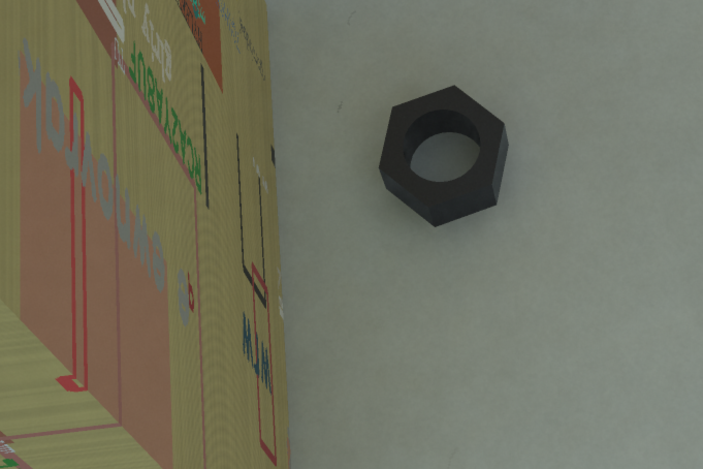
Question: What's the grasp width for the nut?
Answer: 1.8 cm

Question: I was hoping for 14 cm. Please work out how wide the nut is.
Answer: 1.8 cm

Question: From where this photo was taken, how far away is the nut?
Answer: 30.5 cm

